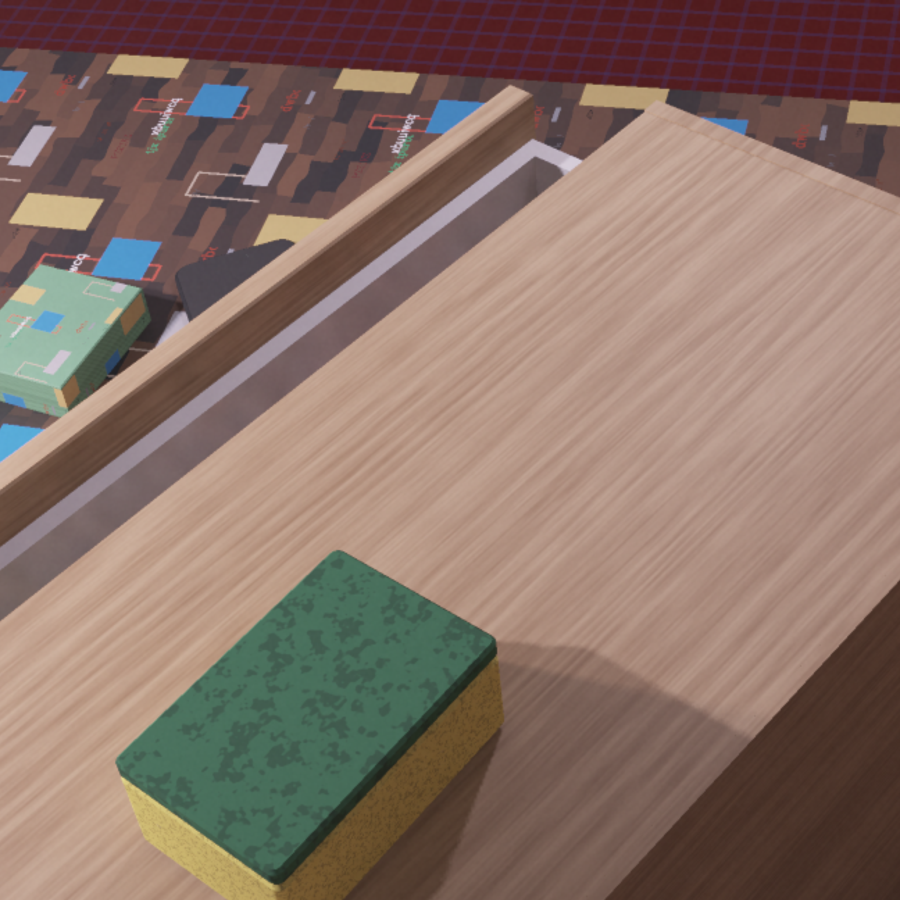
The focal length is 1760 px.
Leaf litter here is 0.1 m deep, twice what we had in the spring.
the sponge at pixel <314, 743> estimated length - 0.09 m
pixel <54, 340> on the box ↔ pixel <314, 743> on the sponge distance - 0.56 m
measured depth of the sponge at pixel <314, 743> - 0.43 m
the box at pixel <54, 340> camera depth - 0.95 m
